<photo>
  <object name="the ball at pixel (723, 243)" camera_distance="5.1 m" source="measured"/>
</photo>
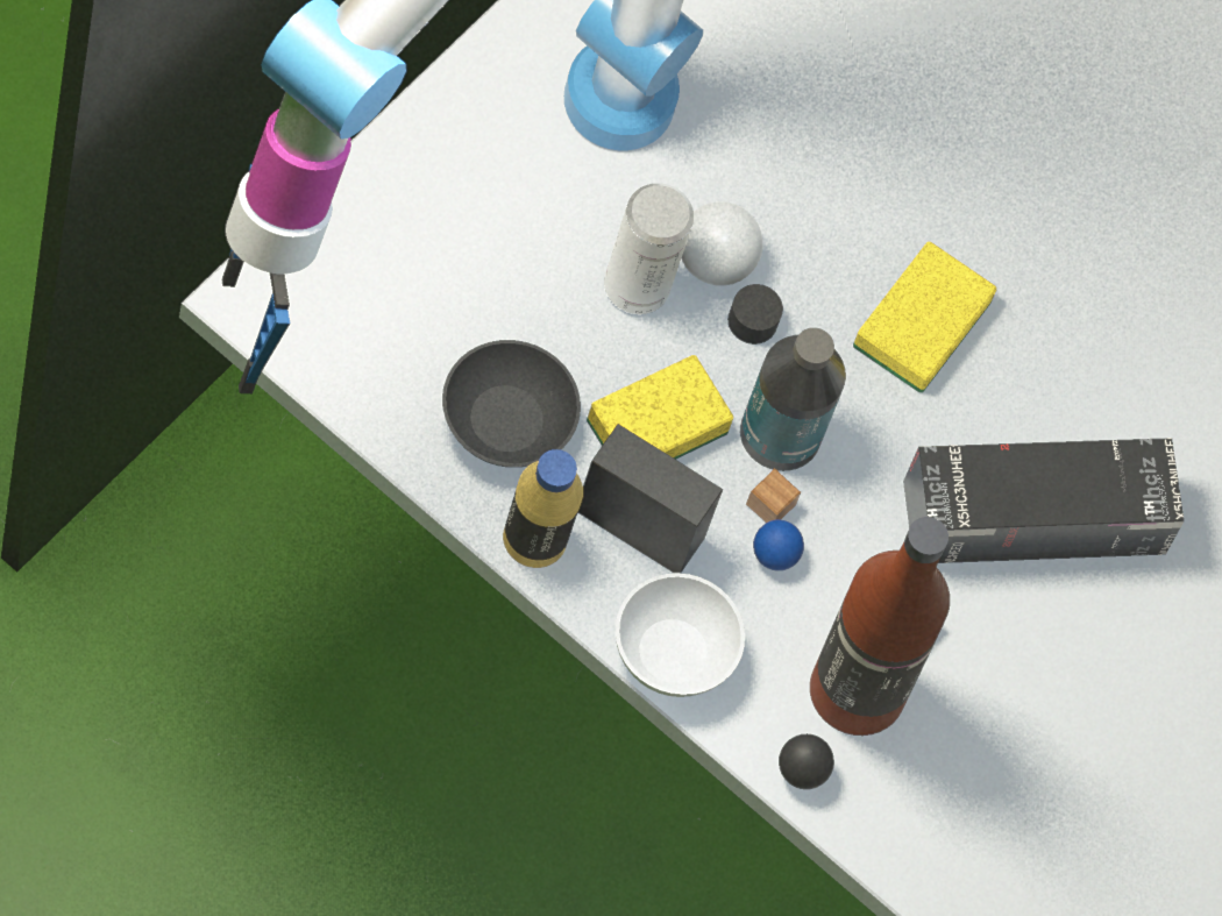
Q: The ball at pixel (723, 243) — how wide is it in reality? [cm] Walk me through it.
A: Depth = 510.0 cm (given)
Endpoints: (689, 235), (761, 254)
Size in the image = √((761 - 689)² + (254 - 235)²) = 74 px
Focal length ≈ 6360 px
True size = depth × size in the image / focal length = 510.0 × 74 / 6360 = 5.9 cm
